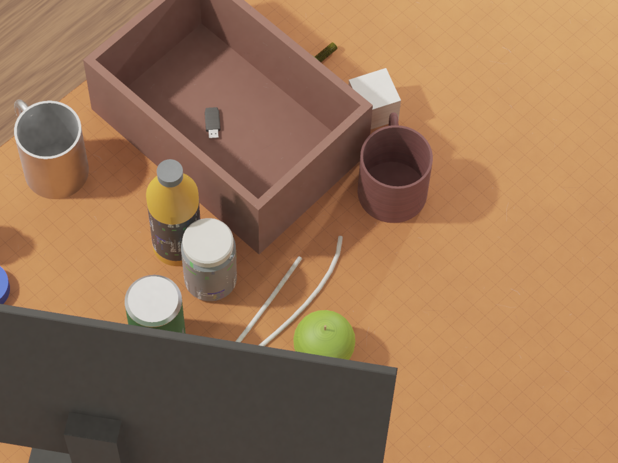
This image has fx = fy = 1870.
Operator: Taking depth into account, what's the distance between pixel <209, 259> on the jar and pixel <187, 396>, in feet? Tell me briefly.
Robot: About 1.3 feet, straight-line.
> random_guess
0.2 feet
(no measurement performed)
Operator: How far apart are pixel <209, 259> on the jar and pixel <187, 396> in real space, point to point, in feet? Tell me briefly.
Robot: About 1.3 feet.
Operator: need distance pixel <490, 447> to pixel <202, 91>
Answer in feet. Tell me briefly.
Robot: Around 2 feet.
